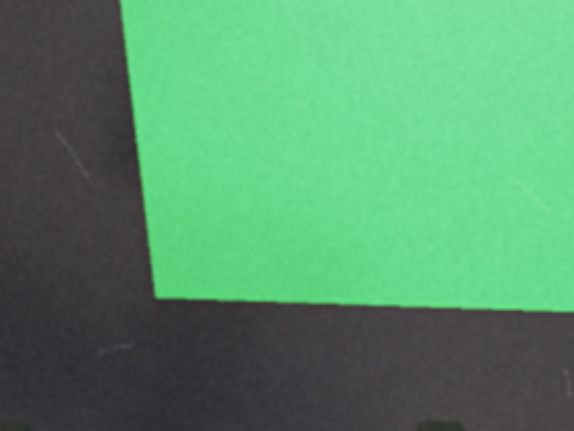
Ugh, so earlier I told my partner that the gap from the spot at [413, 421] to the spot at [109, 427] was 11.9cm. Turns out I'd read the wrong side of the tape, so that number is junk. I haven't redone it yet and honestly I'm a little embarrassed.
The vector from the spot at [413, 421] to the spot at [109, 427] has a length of 11.2cm.
